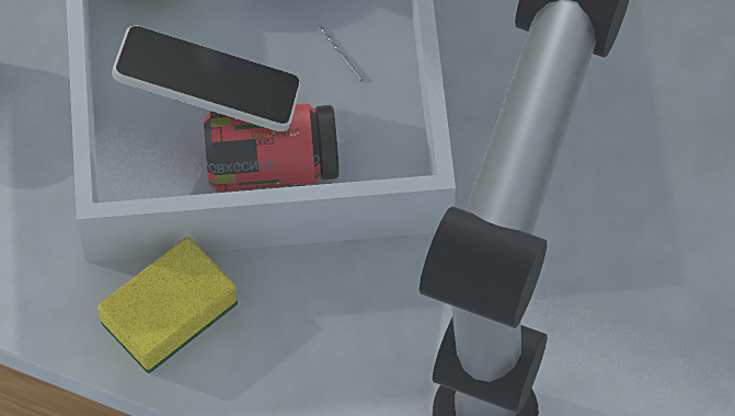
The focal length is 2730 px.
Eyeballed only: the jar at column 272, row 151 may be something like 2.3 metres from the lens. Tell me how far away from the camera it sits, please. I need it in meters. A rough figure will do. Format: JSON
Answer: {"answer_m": 2.2}
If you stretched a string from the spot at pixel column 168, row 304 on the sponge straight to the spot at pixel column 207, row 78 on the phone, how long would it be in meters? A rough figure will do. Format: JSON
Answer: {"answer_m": 0.2}
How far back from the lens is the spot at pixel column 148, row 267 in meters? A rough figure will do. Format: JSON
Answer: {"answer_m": 2.2}
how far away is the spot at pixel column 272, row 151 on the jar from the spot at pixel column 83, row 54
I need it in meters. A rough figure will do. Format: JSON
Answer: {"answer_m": 0.2}
